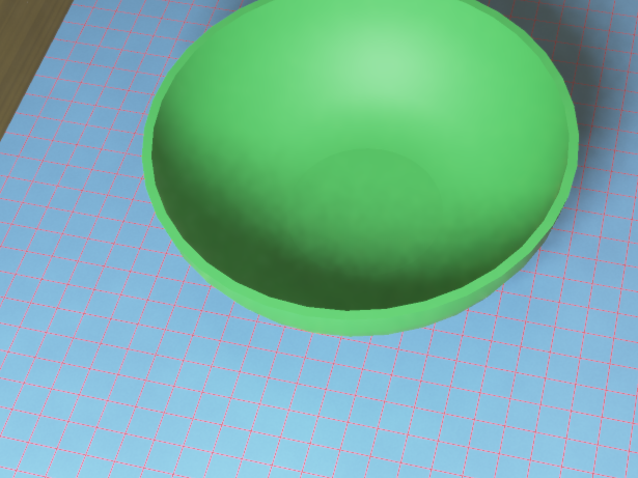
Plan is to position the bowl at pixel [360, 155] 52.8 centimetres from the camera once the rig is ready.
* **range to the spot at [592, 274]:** 41.5 centimetres
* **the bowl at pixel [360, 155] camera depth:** 44.4 centimetres
